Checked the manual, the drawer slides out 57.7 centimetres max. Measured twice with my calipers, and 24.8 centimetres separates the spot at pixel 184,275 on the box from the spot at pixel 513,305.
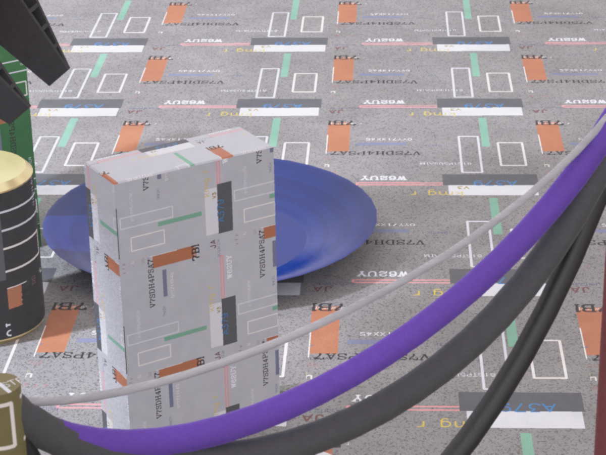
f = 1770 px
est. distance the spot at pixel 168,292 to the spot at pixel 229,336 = 4.1 centimetres
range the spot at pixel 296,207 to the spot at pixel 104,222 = 29 centimetres
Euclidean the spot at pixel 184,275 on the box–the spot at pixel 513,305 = 24.8 centimetres
